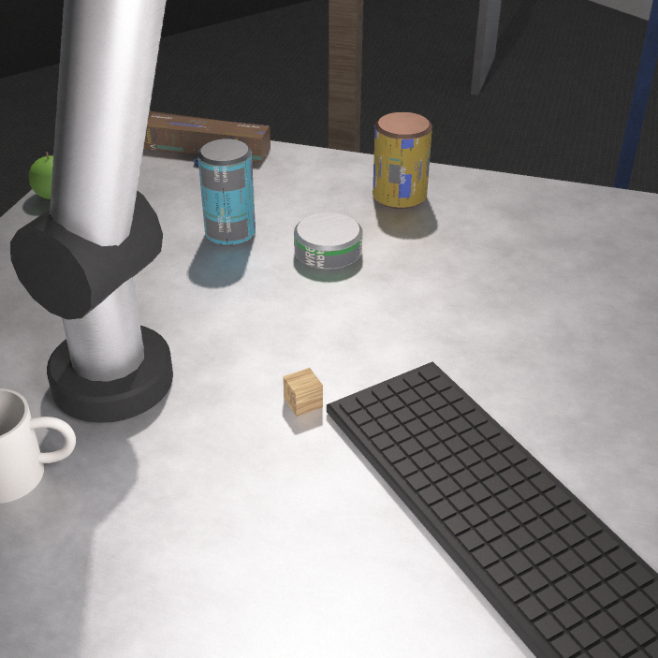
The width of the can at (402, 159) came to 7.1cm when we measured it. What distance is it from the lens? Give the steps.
True span ≈ 7.1 cm (as stated)
Edge pixels: (373, 159), (429, 161)
Span in pixels = √((429 - 373)² + (161 - 159)²) = 56 px
Focal length ≈ 920 px
Distance = focal length × true span / span in pixels = 920 × 7.1 / 56 = 116.6 cm
